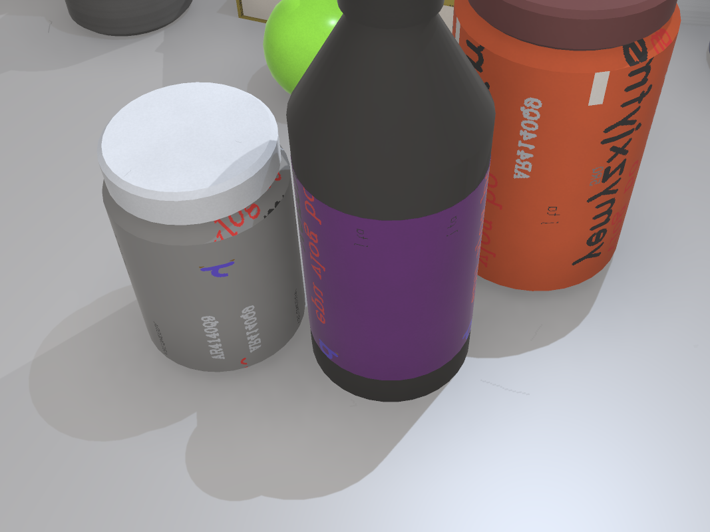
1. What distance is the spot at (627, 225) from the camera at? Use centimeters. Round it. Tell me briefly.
Estimated at 40 cm.
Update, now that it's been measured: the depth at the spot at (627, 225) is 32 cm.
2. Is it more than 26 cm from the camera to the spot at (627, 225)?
Yes
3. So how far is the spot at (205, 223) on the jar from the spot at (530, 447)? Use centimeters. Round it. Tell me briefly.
I get 12 cm.
